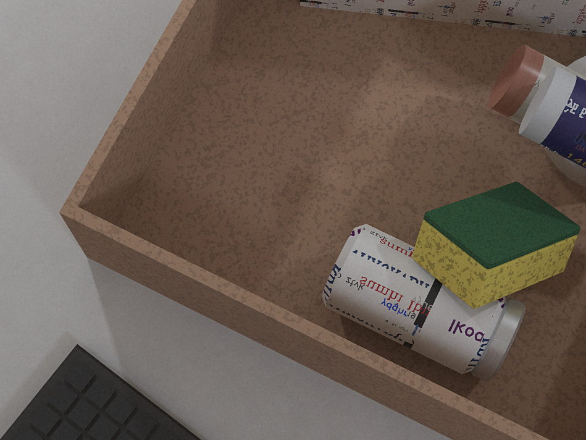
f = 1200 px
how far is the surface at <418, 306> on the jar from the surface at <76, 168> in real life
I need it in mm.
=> approximately 288 mm
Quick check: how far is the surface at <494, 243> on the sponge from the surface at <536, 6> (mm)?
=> approximately 217 mm
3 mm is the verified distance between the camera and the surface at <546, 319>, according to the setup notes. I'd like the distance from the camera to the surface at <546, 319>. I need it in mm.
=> Roughly 890 mm. The 3 mm figure must have the wrong number or unit.
